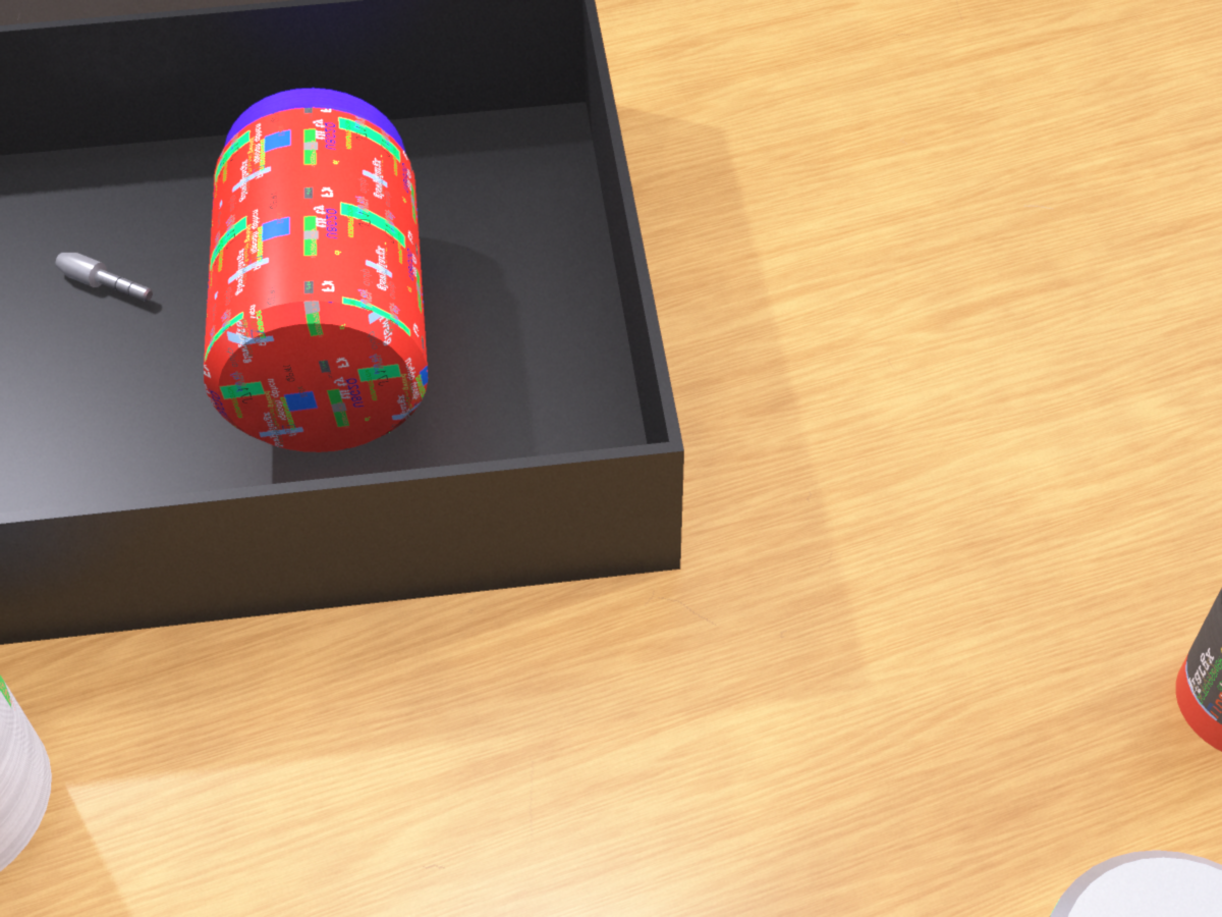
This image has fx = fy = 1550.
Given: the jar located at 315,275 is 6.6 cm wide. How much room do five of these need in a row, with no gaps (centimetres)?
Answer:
33
